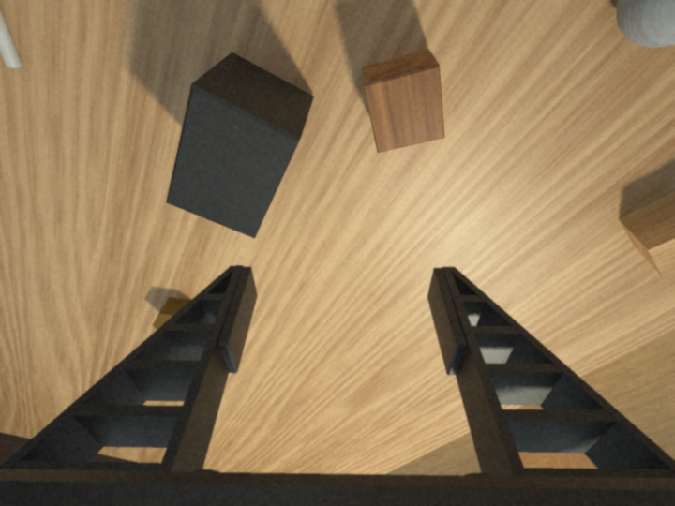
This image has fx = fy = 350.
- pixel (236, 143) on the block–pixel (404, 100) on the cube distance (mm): 69
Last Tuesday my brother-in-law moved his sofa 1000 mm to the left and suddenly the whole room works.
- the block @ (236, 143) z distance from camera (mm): 134
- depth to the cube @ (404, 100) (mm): 143
